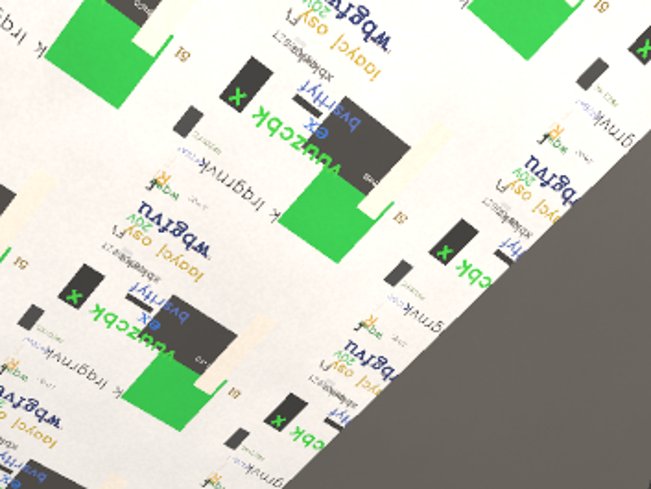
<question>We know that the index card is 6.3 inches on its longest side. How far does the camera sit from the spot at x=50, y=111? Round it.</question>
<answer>approx. 7 inches</answer>
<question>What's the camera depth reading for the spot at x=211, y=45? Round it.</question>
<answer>approx. 7 inches</answer>
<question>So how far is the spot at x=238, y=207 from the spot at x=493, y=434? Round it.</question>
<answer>approx. 3 inches</answer>
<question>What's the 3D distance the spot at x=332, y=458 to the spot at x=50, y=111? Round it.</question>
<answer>approx. 4 inches</answer>
